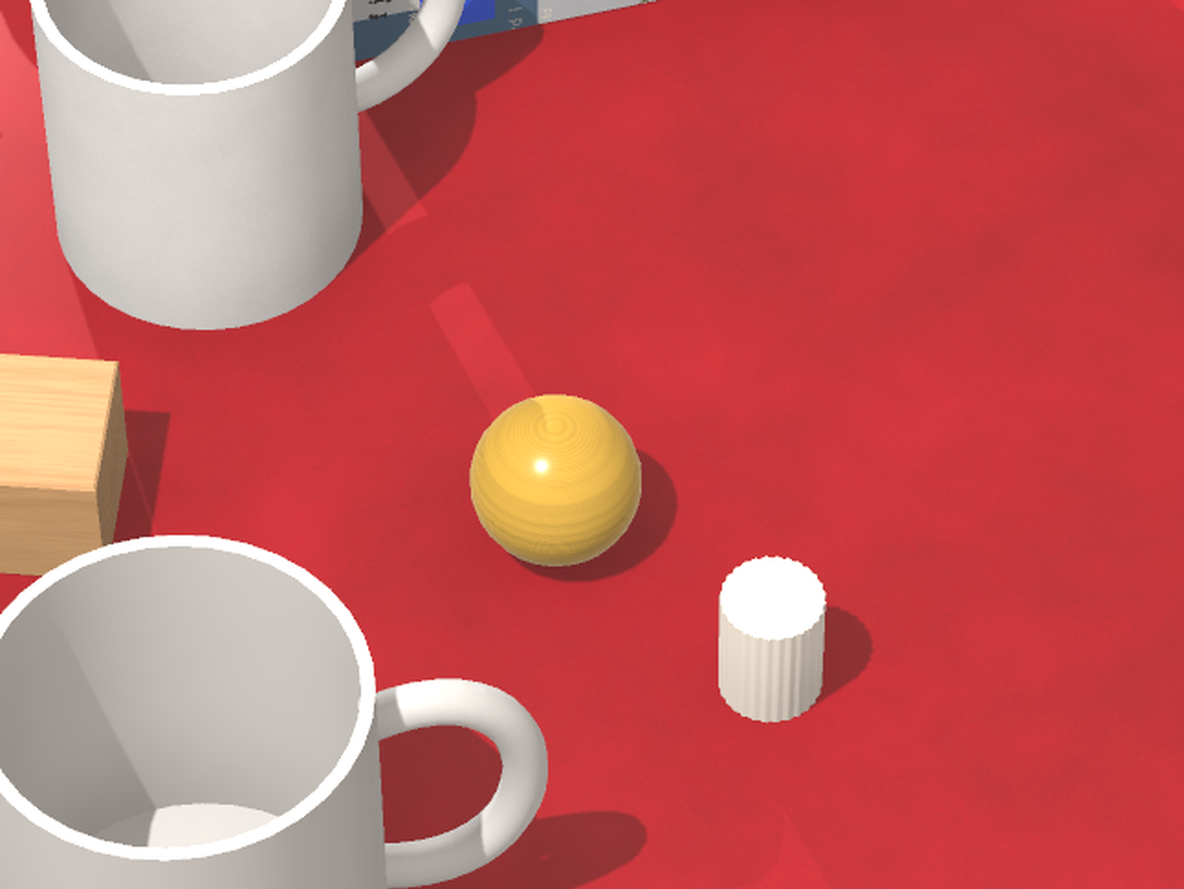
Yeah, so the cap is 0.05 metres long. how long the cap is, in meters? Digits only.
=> 0.05
